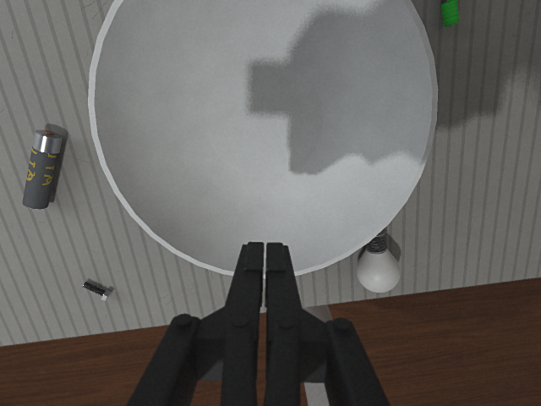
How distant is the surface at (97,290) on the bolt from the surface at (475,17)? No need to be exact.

0.32 m or so.

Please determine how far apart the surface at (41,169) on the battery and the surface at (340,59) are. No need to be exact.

Roughly 0.2 m.

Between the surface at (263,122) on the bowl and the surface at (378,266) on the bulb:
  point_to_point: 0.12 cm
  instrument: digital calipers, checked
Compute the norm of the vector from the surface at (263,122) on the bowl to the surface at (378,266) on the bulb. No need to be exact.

Roughly 0.12 m. The 0.12 cm figure must have the wrong number or unit.

